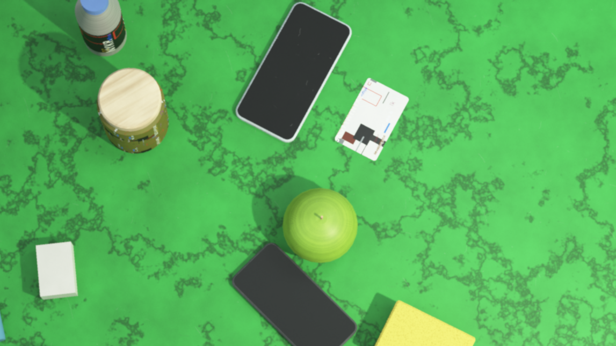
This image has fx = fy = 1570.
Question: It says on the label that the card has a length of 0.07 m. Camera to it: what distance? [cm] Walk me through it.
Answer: Physical size = 7.0 cm (given)
Edge pixels: (354, 150), (388, 88)
Size in the image = sqrt((388 - 354)^2 + (150 - 88)^2) = 71 px
Distance = focal length * physical size / size in the image = 1570 * 7.0 / 71 = 154.8 cm
